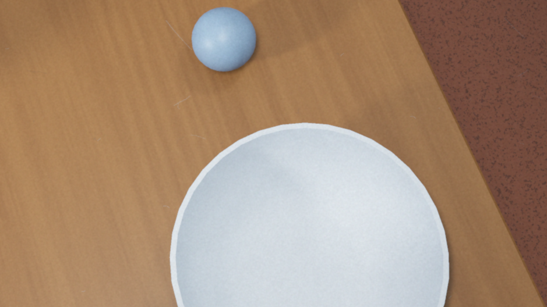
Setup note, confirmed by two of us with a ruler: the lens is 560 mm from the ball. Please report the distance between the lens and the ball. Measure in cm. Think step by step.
Distance from the camera ≈ 56.0 cm (as stated)
No estimate is needed, so the answer is 56.0 cm.
